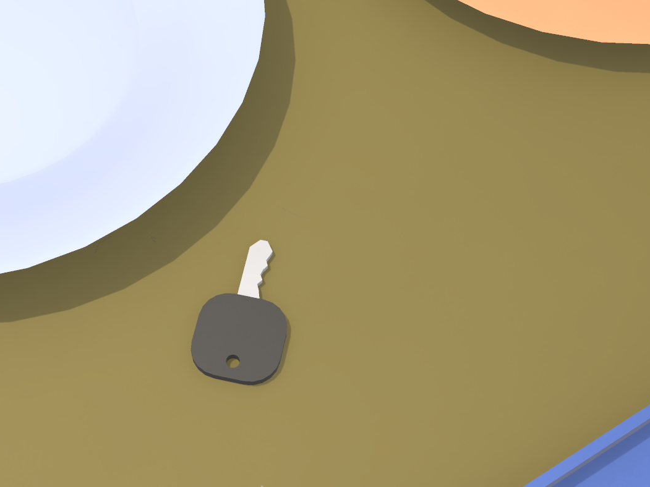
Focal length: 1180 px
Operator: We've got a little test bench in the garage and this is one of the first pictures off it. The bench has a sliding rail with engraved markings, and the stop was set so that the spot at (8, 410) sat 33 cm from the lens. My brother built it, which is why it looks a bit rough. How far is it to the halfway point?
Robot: 16.5 cm
